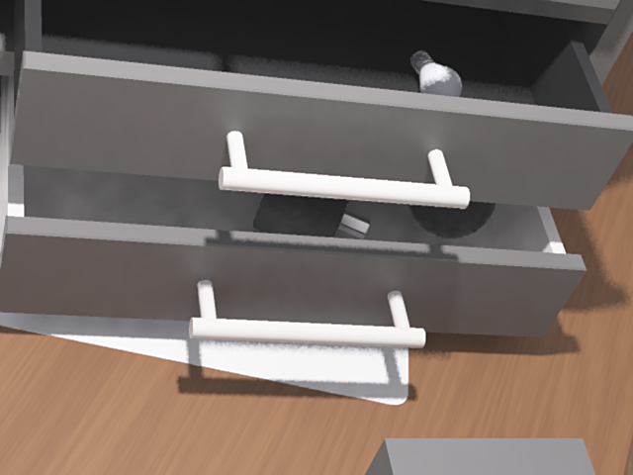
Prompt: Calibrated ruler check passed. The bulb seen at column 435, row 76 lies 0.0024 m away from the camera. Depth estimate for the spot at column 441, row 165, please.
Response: Approximately 0.668 m.

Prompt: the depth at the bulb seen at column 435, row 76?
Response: About 0.74 m, going by the photo. Is 0.0024 m a typo?

